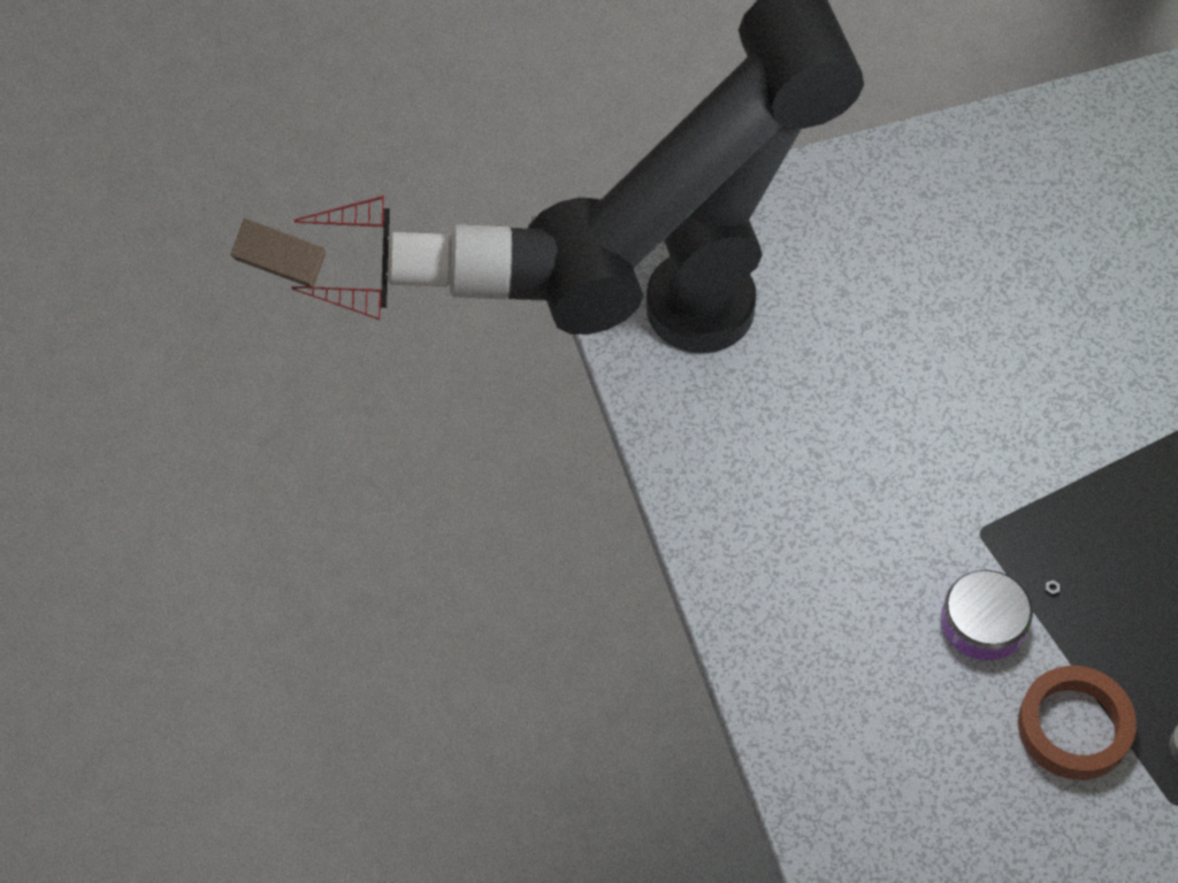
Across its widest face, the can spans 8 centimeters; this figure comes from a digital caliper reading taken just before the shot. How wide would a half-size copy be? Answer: 4 centimeters.
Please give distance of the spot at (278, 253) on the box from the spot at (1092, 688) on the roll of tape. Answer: 83 centimeters.
